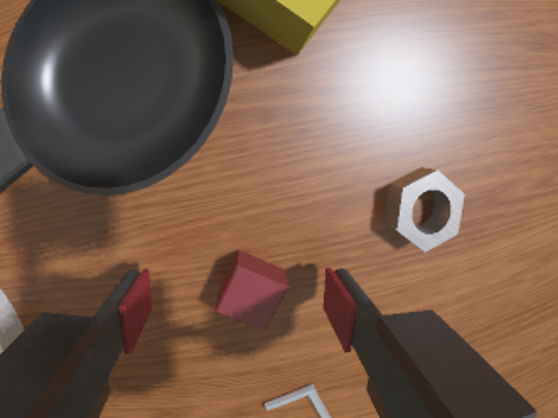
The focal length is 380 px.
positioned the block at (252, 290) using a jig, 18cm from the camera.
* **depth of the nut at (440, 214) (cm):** 20
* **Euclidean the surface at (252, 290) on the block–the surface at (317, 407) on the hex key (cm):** 11
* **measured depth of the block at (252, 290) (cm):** 18
